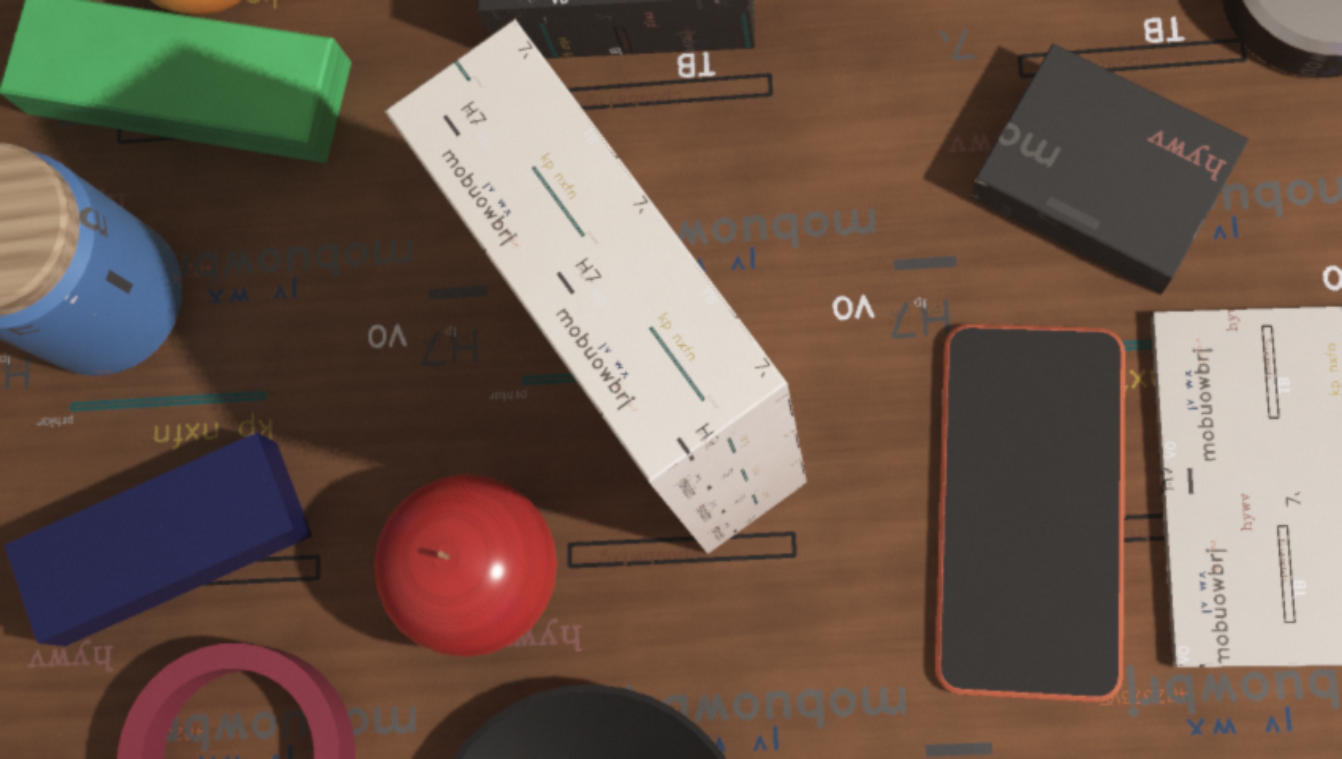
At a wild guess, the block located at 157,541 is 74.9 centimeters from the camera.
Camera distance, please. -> roughly 75.2 centimeters
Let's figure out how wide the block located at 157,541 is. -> roughly 5.1 centimeters
